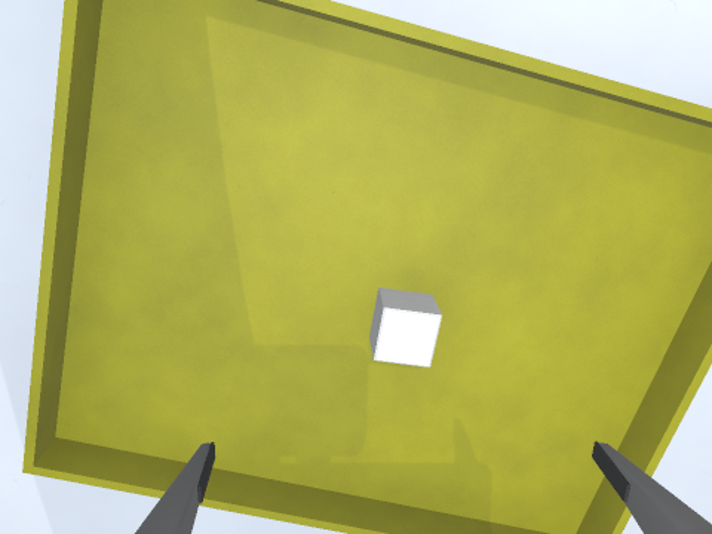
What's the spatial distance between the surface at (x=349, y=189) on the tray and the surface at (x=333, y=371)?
95 mm
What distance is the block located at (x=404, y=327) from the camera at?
247 mm
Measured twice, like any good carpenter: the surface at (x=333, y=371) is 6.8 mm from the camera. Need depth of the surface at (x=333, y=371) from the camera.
That 6.8 mm doesn't fit this picture. I'd estimate 282 mm.
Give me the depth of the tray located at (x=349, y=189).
252 mm
